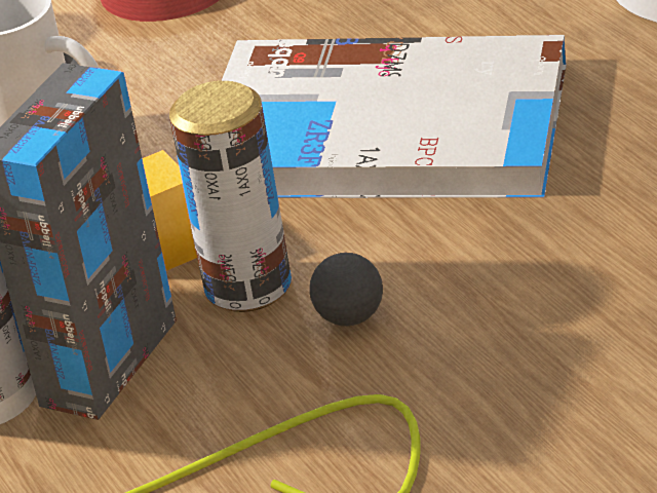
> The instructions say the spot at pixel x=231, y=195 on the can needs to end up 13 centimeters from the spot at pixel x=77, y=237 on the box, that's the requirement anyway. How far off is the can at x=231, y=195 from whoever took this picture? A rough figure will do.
Its depth is about 126 centimeters.
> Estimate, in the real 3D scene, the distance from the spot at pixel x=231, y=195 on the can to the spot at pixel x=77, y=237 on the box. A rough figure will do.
Just about 11 centimeters.
